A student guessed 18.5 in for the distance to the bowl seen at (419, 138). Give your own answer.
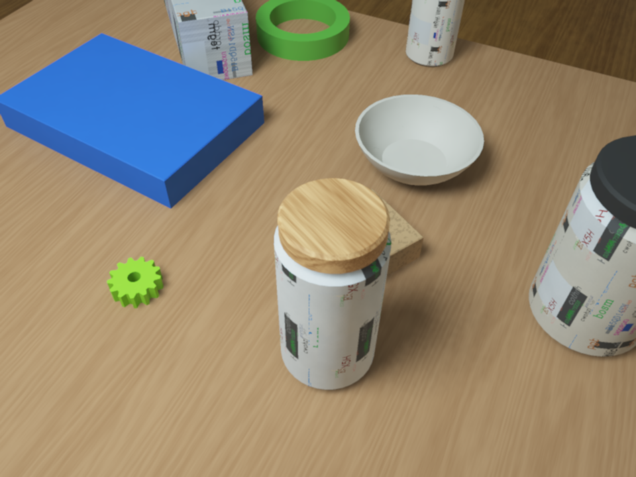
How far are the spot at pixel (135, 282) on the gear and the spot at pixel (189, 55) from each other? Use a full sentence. Taking depth into account, the spot at pixel (135, 282) on the gear and the spot at pixel (189, 55) are 10.7 in apart.
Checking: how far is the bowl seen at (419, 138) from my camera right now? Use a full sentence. The range from the camera to the bowl seen at (419, 138) is 22.5 in.
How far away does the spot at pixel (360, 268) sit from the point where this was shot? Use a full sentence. Seen from the camera, the spot at pixel (360, 268) lies at a depth of 12.2 in.
